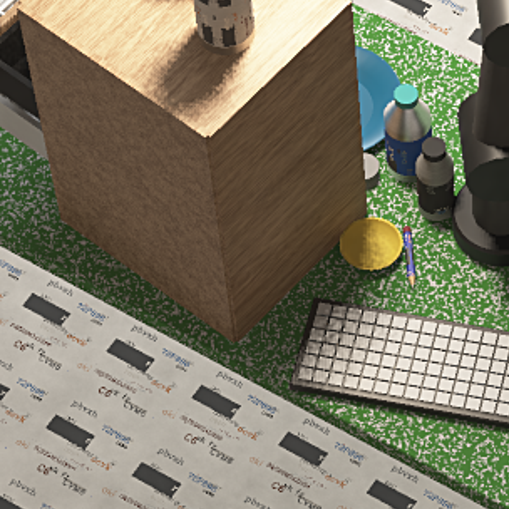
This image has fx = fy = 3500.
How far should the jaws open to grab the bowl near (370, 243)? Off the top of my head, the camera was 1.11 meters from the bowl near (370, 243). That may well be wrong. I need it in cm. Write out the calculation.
Distance from the camera ≈ 438.0 cm
Edge pixels: (340, 243), (401, 243)
Size in the image = 401 − 340 = 61 px
True size = distance from the camera × size in the image ÷ focal length = 438.0 × 61 ÷ 3500 = 7.6 cm
